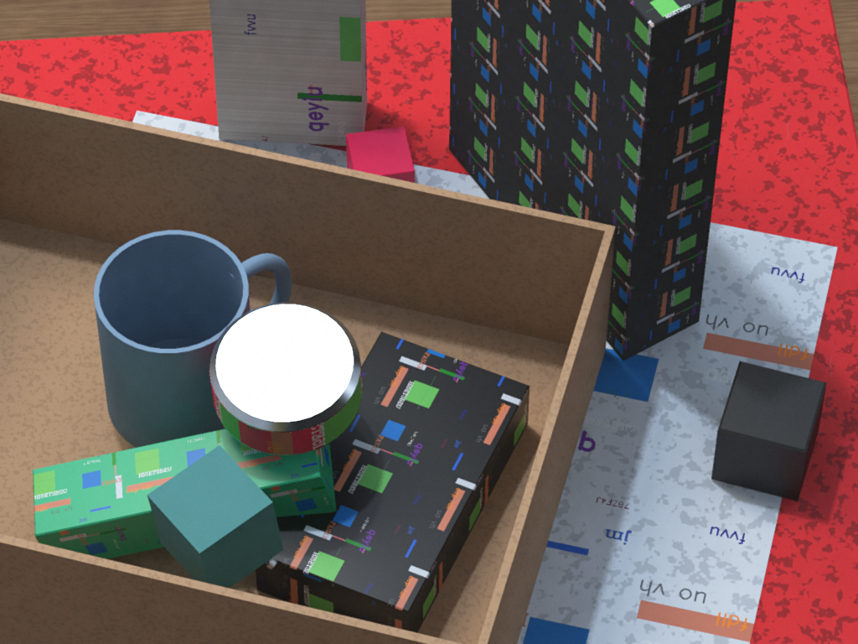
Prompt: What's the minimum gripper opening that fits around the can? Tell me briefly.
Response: 0.08 m, roughly.

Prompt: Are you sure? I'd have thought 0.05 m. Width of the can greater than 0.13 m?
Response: no

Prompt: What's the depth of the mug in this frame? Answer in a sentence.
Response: I'd estimate 2 m.

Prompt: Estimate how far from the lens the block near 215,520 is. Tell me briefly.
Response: Close to 1.81 m.

